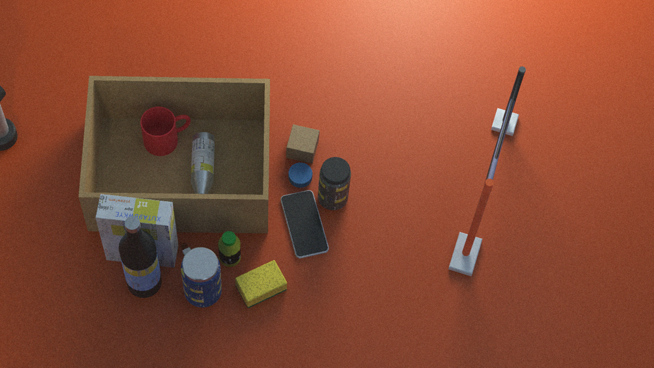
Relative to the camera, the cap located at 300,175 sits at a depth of 3 m.
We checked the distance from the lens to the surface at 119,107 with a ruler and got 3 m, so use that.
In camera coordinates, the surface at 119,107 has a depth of 3 m.
